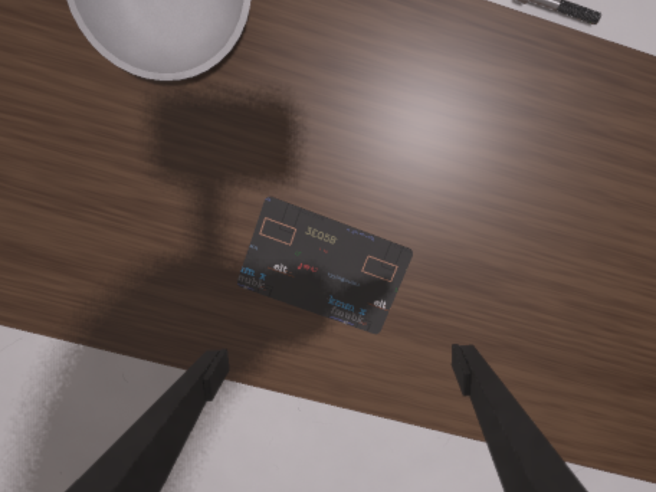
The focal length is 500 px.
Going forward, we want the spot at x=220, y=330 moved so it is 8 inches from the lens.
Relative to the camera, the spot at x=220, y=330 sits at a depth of 11 inches.
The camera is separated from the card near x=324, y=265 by 11 inches.
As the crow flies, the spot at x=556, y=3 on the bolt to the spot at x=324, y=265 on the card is 7 inches.
